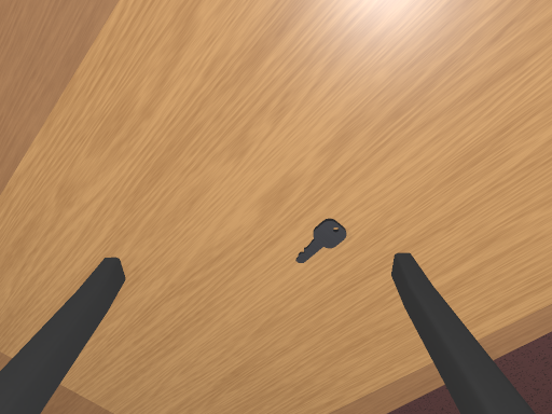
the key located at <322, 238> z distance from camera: 249mm
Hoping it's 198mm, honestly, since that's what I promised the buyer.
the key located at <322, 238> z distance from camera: 249mm
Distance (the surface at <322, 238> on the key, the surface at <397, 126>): 87mm
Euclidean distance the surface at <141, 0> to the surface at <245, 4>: 54mm
